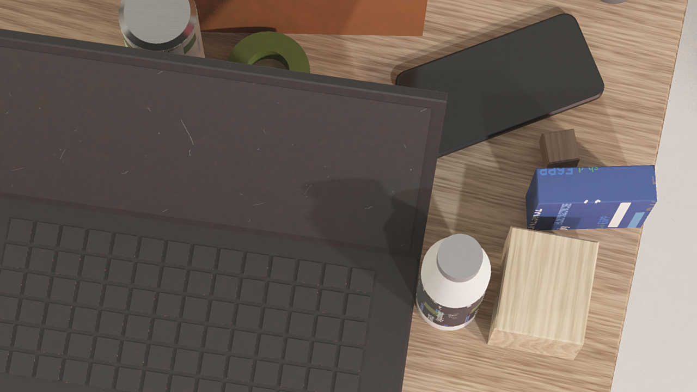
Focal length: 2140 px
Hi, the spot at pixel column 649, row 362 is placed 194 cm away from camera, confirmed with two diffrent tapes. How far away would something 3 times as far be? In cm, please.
582 cm.
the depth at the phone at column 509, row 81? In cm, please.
132 cm.
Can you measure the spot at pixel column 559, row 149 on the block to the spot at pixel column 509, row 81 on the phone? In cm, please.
6 cm.
